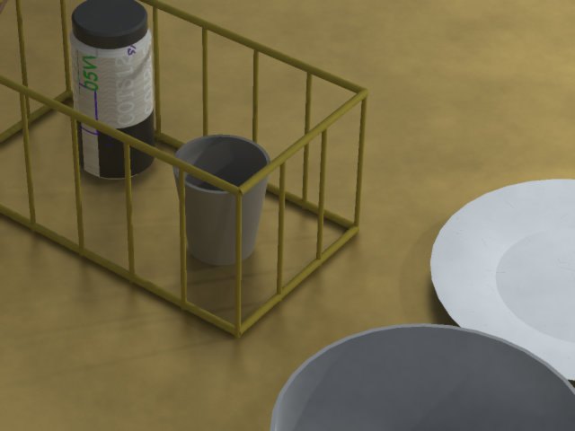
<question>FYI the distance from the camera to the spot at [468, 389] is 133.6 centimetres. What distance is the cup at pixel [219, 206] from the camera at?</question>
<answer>~150.8 centimetres.</answer>
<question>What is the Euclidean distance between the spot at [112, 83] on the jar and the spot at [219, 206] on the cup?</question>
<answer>~16.8 centimetres.</answer>
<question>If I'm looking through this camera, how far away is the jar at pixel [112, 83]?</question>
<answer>~158.2 centimetres.</answer>
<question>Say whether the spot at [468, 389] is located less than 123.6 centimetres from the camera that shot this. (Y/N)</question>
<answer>N.</answer>
